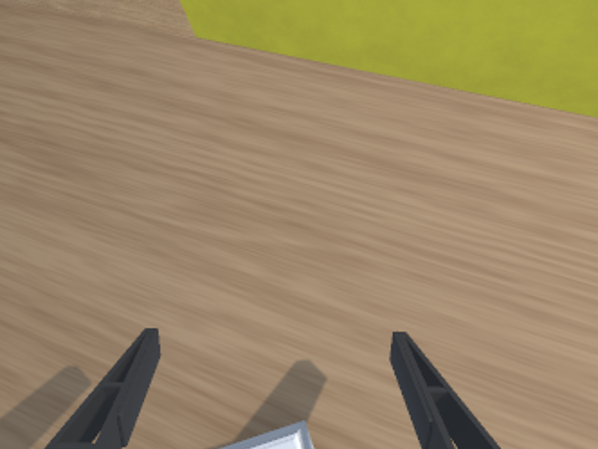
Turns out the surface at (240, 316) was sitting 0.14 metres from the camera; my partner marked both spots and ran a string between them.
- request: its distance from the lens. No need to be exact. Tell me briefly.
Using the given value, 0.14 metres.

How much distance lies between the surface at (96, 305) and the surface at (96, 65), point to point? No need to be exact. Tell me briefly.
I get 0.1 metres.

